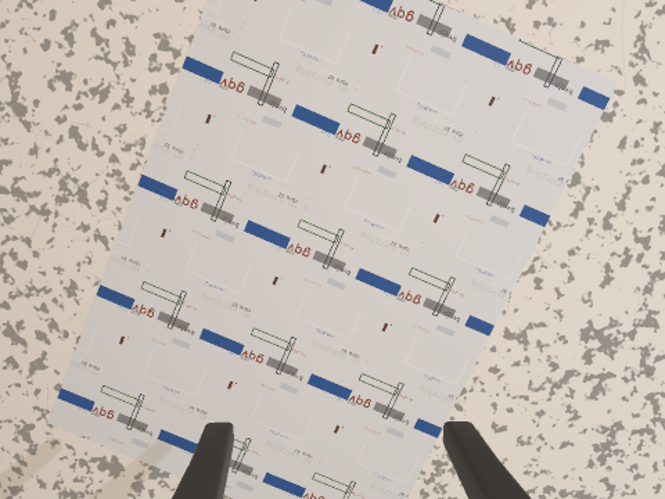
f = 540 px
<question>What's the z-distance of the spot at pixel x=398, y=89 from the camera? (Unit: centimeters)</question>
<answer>28.1 cm, roughly.</answer>
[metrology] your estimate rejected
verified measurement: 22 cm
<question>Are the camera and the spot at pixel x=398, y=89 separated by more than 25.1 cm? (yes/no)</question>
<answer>no</answer>
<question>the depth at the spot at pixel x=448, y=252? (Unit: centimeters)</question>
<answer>23.1 cm from the camera.</answer>
